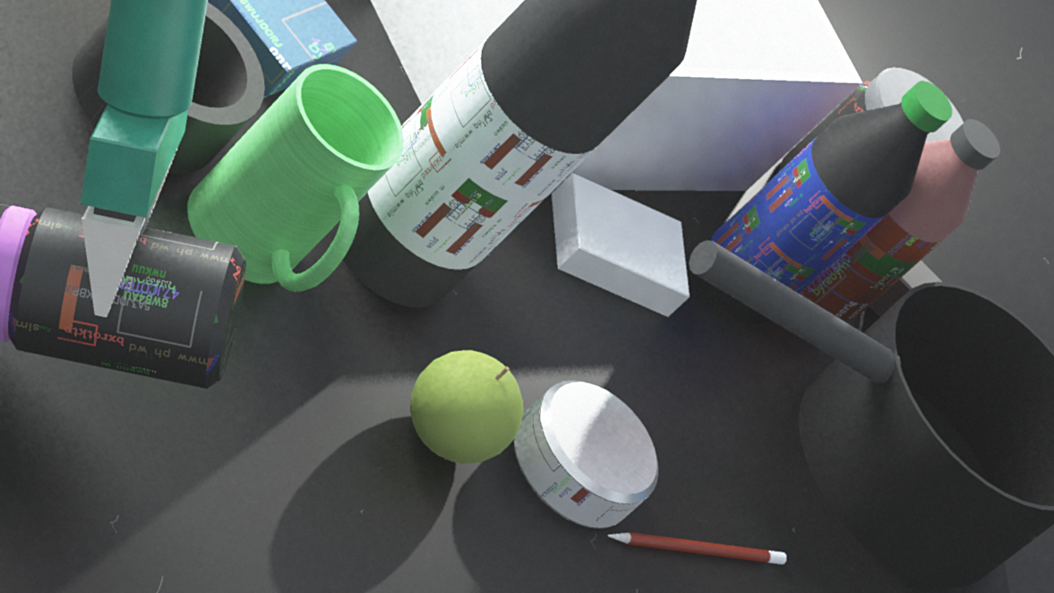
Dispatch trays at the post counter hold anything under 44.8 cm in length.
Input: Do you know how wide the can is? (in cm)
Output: Close to 8 centimeters.
